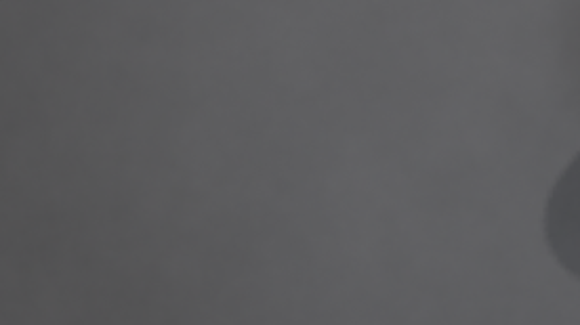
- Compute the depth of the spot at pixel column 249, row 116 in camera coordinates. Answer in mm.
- 504 mm
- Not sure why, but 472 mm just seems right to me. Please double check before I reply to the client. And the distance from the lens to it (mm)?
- 504 mm
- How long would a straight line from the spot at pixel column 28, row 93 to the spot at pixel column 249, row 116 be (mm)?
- 106 mm
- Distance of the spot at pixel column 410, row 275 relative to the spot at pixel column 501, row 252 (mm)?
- 47 mm
